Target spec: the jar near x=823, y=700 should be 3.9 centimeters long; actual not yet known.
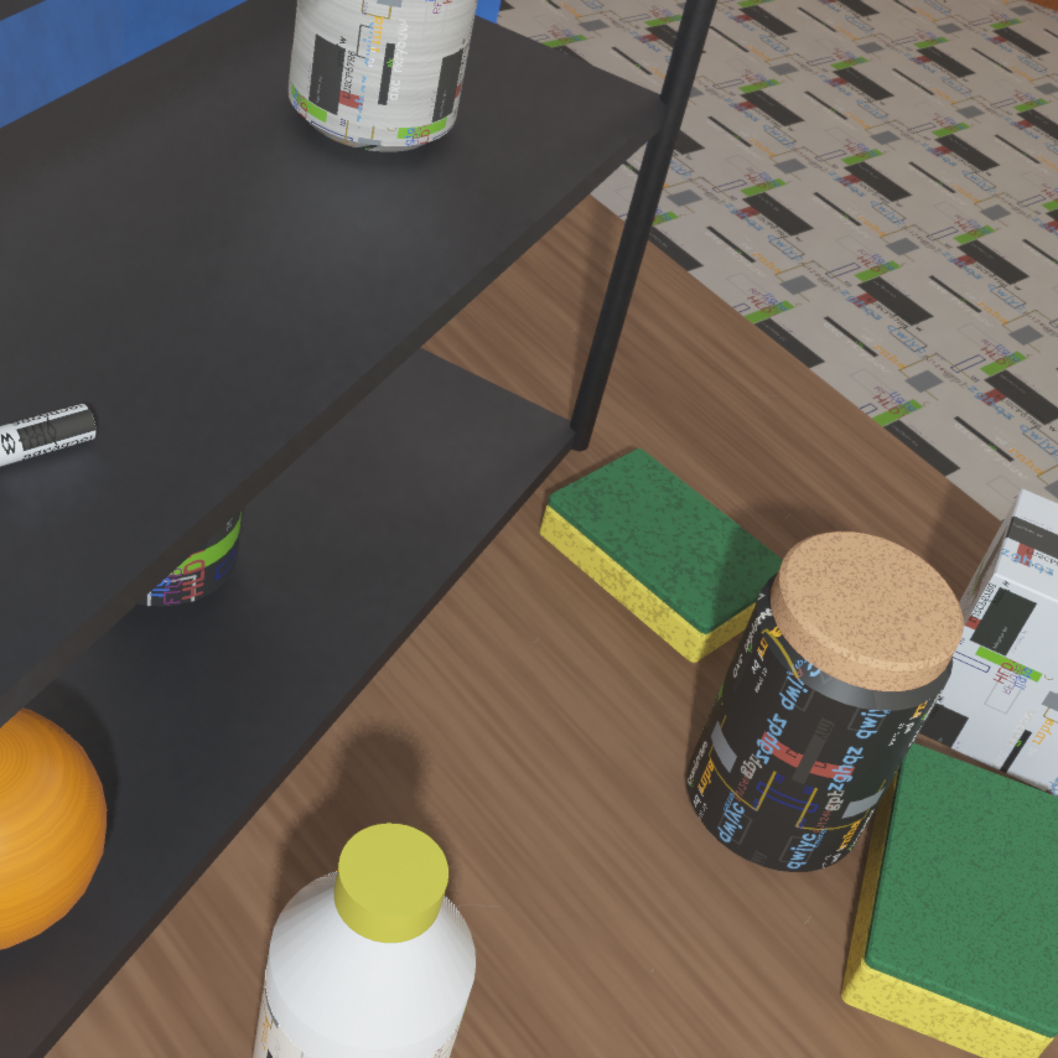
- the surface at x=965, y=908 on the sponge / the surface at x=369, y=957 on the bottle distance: 26.6 centimeters
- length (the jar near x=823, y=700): 13.8 centimeters
